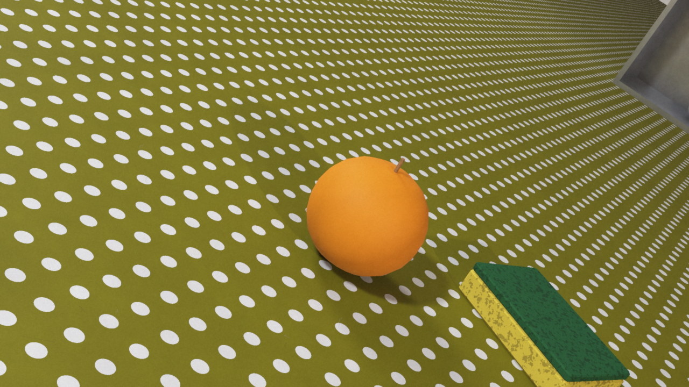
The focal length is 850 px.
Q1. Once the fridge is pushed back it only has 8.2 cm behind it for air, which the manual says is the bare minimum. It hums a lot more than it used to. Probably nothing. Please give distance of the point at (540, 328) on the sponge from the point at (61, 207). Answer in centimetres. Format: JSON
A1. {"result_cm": 31.4}

